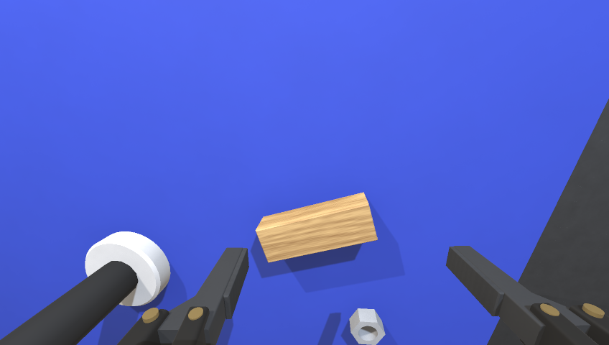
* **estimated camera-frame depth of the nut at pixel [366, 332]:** 25.9 cm
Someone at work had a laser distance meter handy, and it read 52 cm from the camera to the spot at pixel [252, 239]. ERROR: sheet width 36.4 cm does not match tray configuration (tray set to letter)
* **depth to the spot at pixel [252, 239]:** 52 cm
